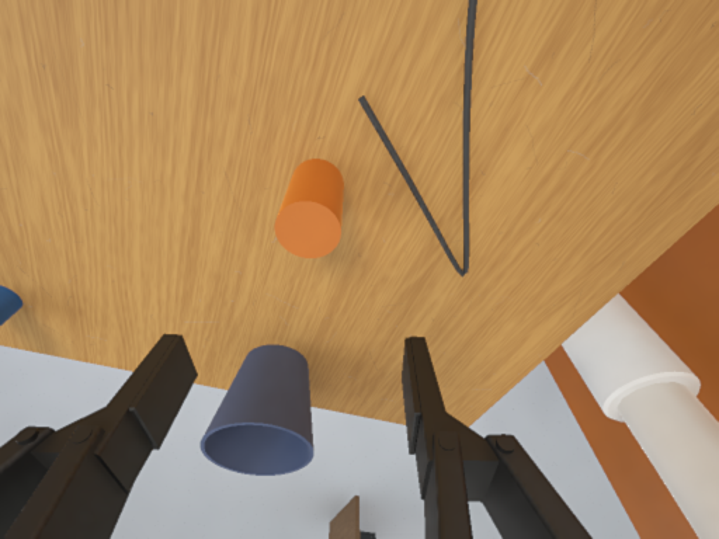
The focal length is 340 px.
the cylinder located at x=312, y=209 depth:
17 cm.
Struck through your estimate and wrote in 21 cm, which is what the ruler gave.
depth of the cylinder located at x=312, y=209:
21 cm.
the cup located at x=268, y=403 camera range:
33 cm.
